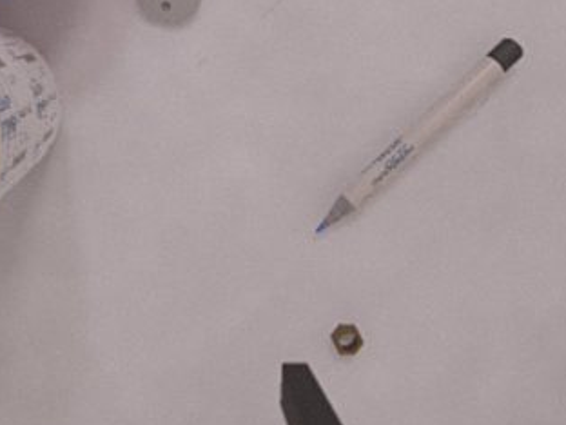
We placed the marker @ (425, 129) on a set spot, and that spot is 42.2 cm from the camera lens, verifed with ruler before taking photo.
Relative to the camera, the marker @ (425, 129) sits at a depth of 42.2 cm.
